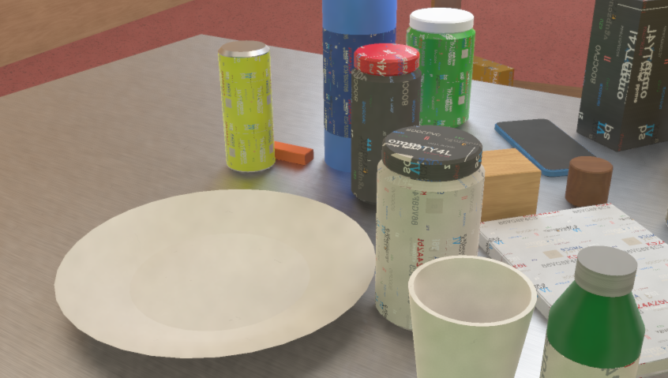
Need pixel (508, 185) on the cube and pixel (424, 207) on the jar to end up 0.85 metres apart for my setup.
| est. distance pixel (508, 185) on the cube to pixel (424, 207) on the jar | 0.2 metres |
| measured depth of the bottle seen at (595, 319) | 0.382 metres |
